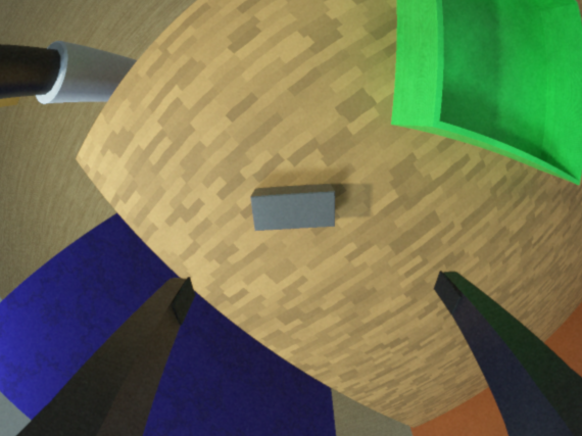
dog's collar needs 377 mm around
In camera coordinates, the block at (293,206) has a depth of 221 mm.
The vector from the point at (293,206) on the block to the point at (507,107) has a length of 301 mm.
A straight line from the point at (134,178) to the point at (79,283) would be 394 mm long.
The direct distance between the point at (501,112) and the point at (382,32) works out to 177 mm.
